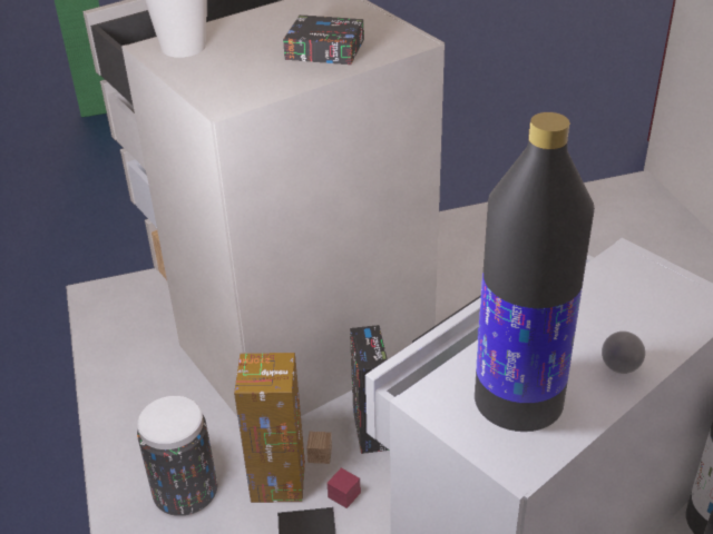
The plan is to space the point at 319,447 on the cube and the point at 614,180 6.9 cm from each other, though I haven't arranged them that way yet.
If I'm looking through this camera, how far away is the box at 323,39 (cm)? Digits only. 112.2
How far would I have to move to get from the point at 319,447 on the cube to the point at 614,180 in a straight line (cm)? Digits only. 87.7
